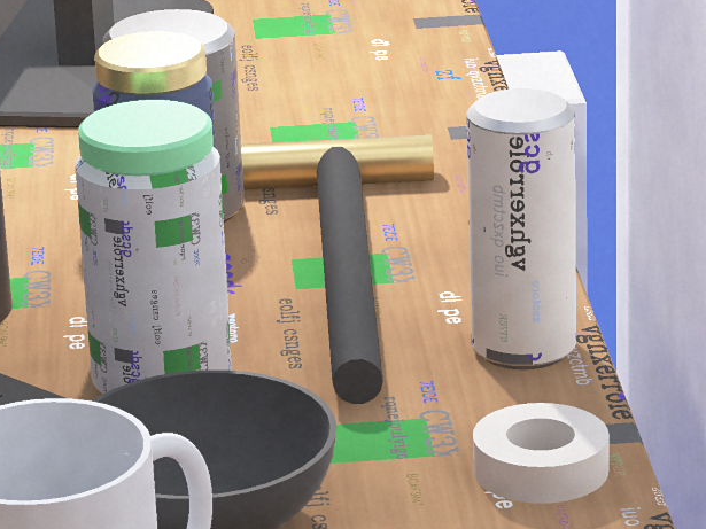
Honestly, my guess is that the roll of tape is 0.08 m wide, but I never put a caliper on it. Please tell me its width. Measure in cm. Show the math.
Distance ≈ 134.8 cm
Opposite edges: (473, 453), (607, 453)
Span in the image = 607 − 473 = 134 px
Focal length ≈ 2920 px
Physical span = distance × span in the image / focal length = 134.8 × 134 / 2920 = 6.2 cm
